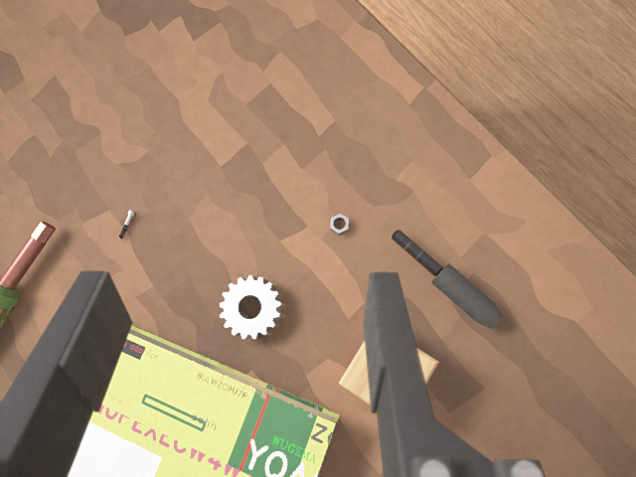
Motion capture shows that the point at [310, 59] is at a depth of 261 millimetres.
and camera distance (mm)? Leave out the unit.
261

